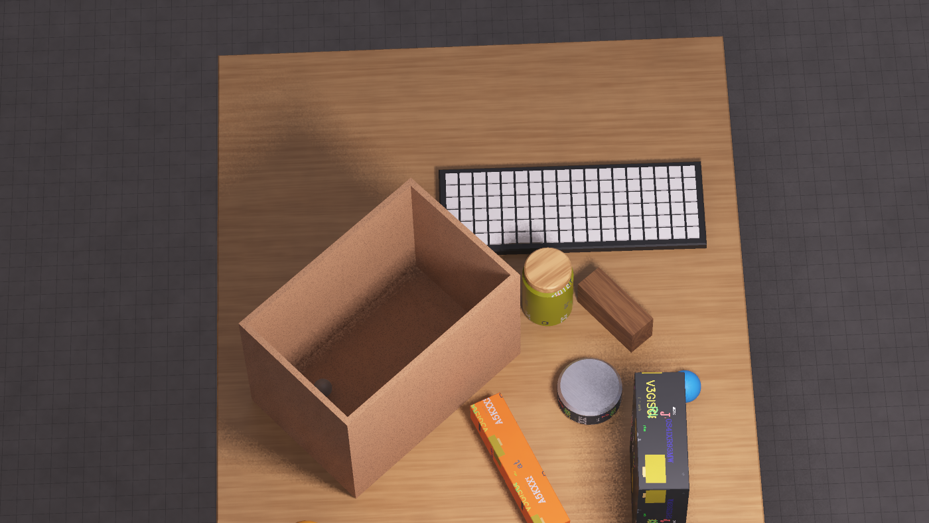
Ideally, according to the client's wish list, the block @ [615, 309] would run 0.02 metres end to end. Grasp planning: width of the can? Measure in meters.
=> 0.08 metres.
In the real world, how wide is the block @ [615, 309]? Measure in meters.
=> 0.05 metres.
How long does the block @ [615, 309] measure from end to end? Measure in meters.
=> 0.11 metres.
